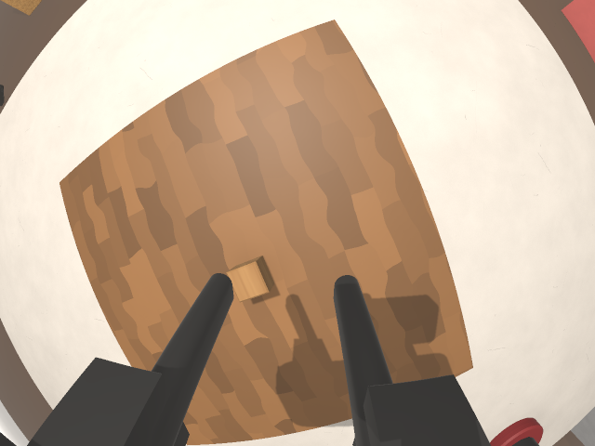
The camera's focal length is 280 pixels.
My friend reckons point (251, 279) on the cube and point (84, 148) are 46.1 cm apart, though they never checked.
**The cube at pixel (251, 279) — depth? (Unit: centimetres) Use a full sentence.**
The distance from the camera to the cube at pixel (251, 279) is 19.3 cm.

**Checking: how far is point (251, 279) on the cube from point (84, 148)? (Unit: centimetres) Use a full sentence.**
A string stretched from point (251, 279) on the cube to point (84, 148) would measure 22.9 cm.

